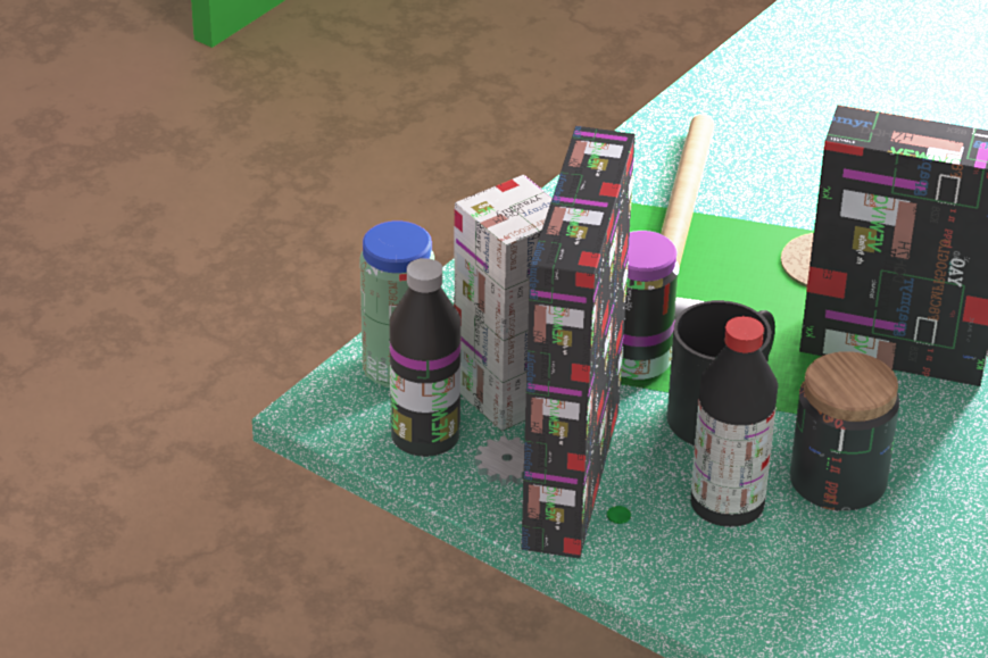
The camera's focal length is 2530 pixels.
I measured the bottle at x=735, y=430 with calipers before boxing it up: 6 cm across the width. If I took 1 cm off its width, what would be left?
5 cm
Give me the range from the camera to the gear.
209 cm
